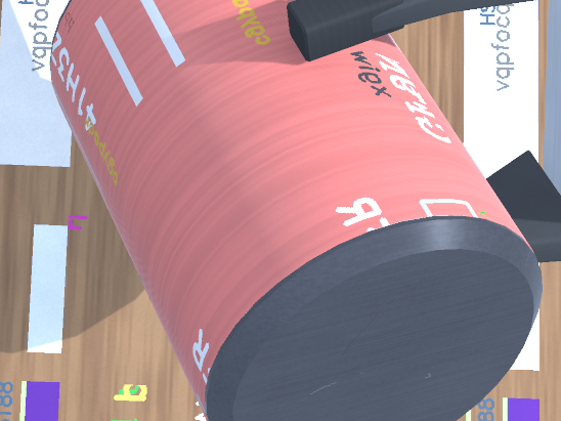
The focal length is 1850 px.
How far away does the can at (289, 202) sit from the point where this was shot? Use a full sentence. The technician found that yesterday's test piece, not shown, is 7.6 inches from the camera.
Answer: In camera coordinates, the can at (289, 202) has a depth of 13.9 inches.
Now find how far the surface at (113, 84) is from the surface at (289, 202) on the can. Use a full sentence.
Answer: Measured point to point, the surface at (289, 202) on the can and the surface at (113, 84) are 2.4 inches apart.
